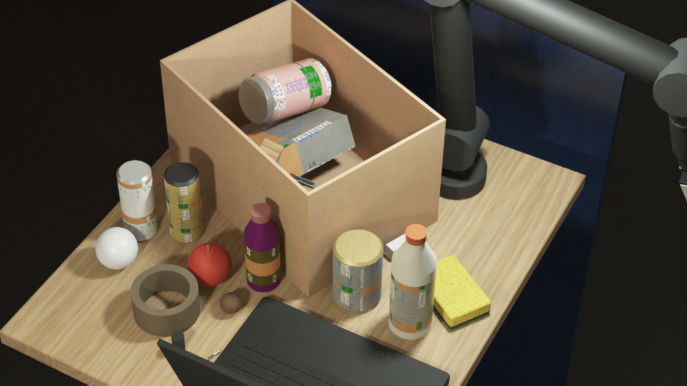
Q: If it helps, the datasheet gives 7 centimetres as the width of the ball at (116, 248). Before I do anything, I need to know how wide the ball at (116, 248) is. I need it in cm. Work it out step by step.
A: Actual size: about 7.0 cm, as given
There's nothing to calculate: the width is 7.0 cm.
